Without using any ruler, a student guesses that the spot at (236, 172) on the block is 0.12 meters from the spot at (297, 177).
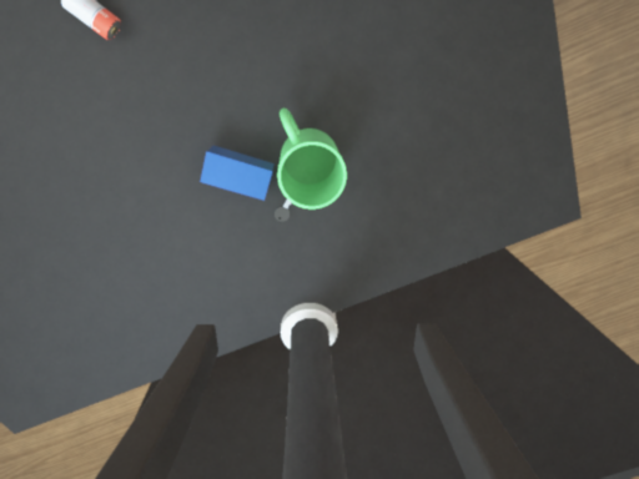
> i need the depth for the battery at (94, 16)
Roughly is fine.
0.4 meters
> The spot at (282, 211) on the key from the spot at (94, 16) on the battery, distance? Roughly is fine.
0.3 meters
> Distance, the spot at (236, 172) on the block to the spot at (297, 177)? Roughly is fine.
0.09 meters
